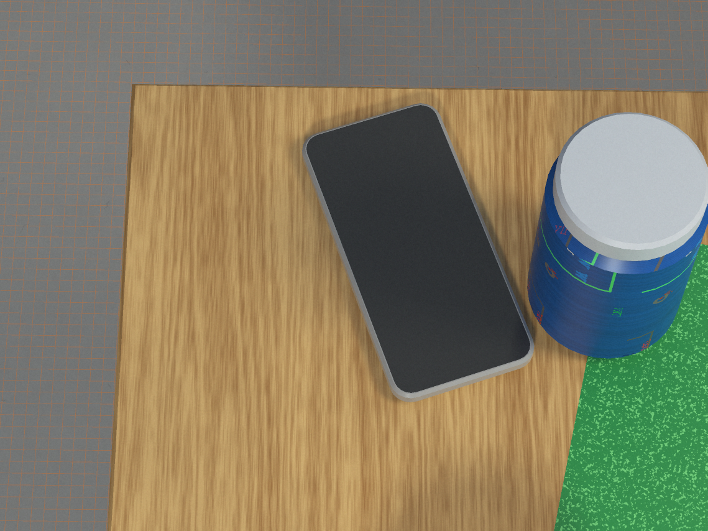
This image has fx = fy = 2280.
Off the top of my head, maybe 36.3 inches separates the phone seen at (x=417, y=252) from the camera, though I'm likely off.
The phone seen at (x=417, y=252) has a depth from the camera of 42.6 inches.
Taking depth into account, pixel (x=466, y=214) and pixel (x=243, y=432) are 6 inches apart.
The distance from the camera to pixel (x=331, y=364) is 42 inches.
